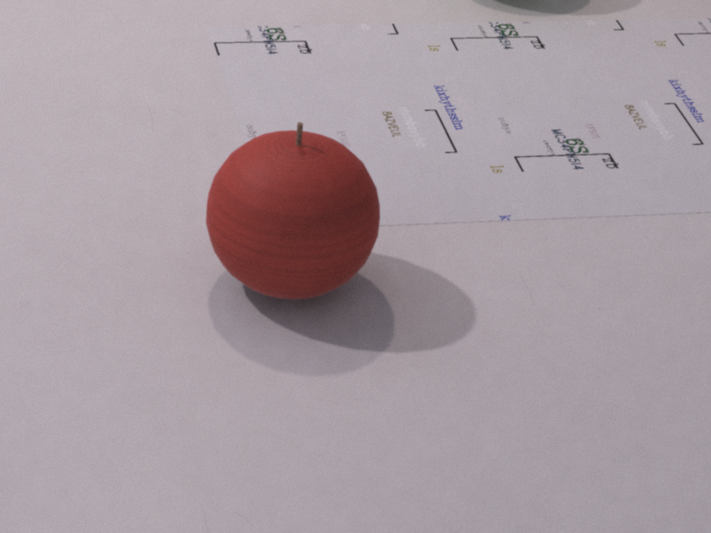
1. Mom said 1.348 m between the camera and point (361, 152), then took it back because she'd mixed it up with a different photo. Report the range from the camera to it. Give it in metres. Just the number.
1.031
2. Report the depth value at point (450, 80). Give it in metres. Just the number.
1.104
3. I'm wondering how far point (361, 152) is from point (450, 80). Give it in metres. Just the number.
0.097
